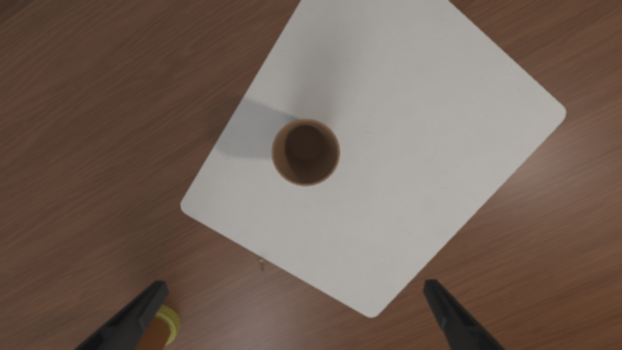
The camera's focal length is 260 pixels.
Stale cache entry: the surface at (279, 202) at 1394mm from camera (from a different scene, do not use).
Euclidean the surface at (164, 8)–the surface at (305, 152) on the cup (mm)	279
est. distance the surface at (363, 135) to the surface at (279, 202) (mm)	180
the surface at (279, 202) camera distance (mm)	441
